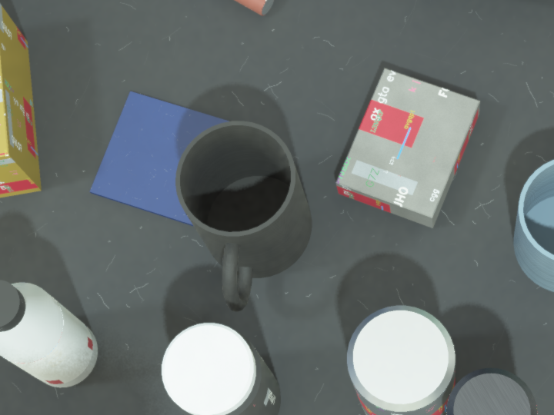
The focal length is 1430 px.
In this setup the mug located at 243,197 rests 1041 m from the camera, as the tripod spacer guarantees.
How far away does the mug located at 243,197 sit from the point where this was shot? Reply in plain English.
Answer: It looks closer to 1041mm, so I'd double-check that 1041 m.
